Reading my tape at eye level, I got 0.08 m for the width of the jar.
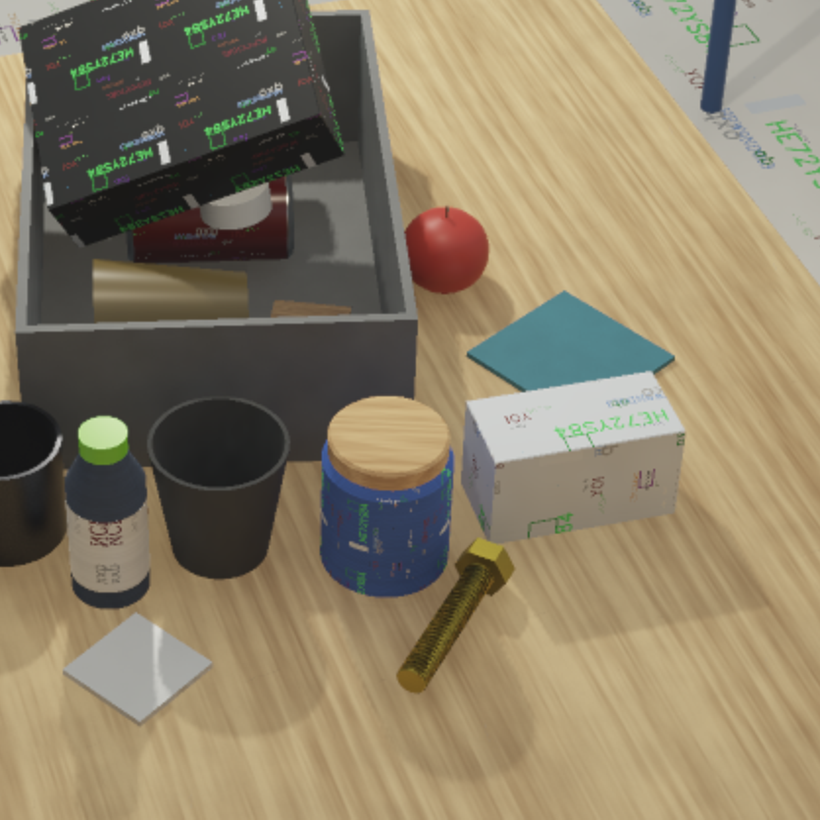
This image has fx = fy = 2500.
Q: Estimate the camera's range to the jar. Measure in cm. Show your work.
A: True size ≈ 8.0 cm (your figure)
Endpoints: (323, 495), (450, 499)
Apparent size = sqrt((450 - 323)^2 + (499 - 495)^2) = 127 px
Distance = focal length * true size / apparent size = 2500 * 8.0 / 127 = 157.5 cm
